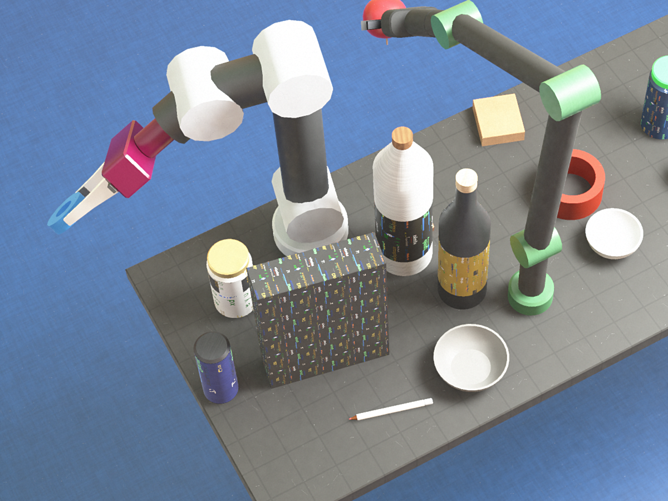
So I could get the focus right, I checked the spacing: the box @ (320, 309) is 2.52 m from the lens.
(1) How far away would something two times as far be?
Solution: That comes to 5.04 m.
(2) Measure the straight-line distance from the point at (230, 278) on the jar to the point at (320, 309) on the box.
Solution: 0.2 m
